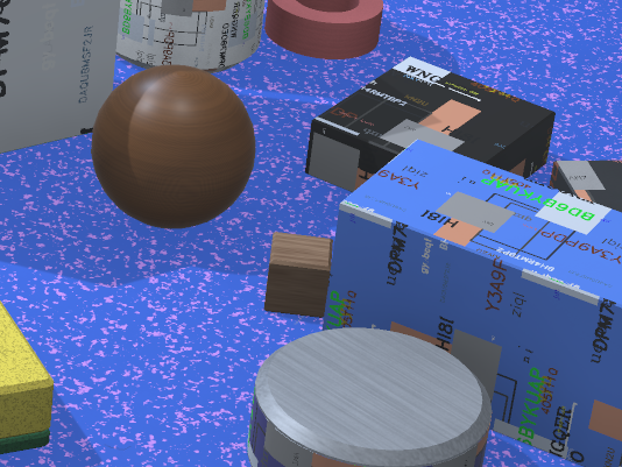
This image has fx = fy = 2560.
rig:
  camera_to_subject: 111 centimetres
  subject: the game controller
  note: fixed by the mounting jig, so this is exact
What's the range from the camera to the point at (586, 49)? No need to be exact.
125 centimetres
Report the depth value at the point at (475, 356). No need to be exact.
95 centimetres
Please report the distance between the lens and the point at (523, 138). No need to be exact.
111 centimetres
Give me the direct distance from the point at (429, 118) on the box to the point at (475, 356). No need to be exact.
19 centimetres
